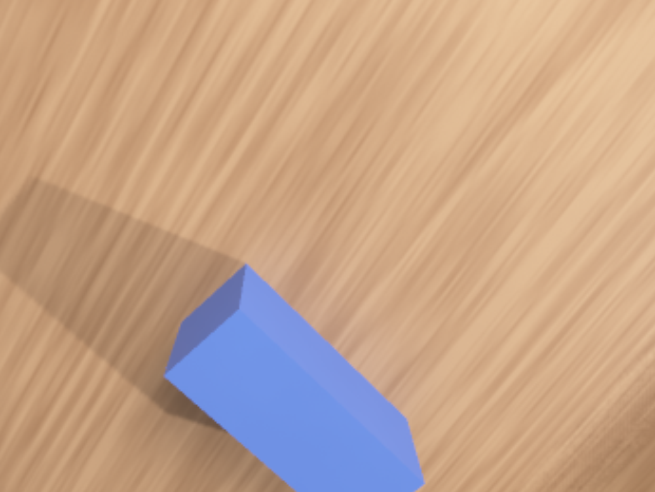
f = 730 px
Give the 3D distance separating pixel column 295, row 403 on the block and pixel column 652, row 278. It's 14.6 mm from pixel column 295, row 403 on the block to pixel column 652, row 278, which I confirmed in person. I think there's been a mix-up: it looks like 14.6 cm, not 14.6 mm.
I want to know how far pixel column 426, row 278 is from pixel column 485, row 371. 4.8 cm
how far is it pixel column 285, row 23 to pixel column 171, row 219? 8 cm
